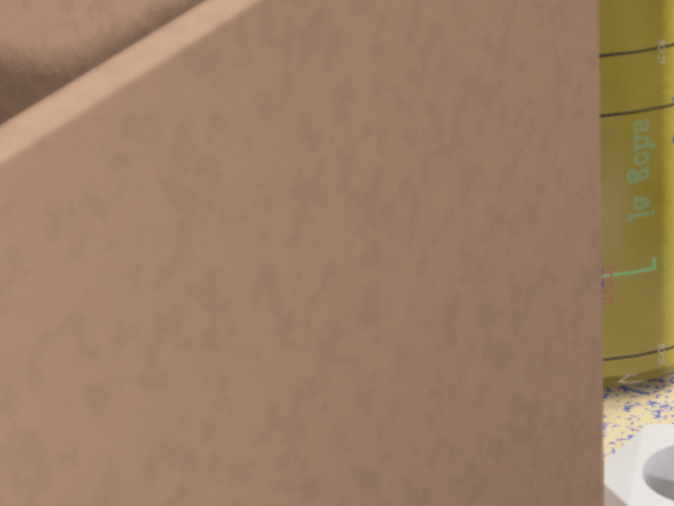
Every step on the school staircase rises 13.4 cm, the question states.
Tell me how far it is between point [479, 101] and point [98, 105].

9.7 cm

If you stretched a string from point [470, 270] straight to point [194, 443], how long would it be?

7.5 cm

